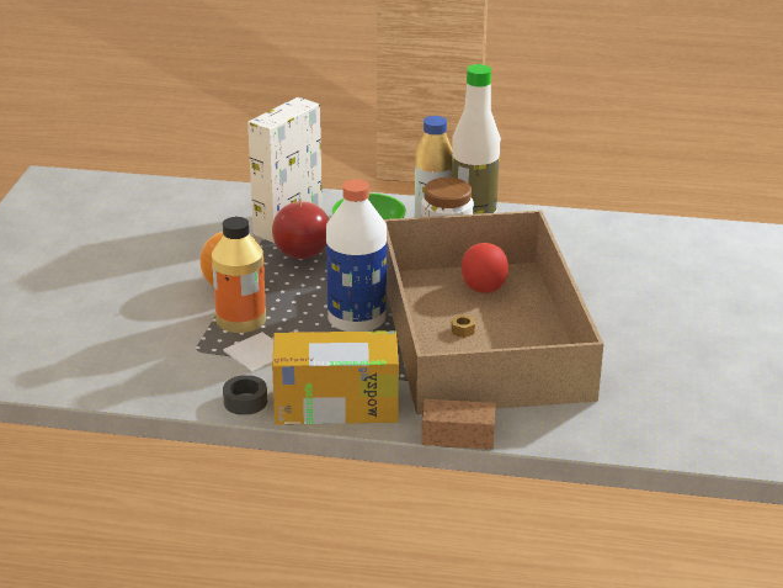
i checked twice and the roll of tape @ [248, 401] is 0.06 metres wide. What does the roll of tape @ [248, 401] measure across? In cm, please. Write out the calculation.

Real size = 6.0 cm (from the question)
There's nothing to calculate: the width is 6.0 cm.
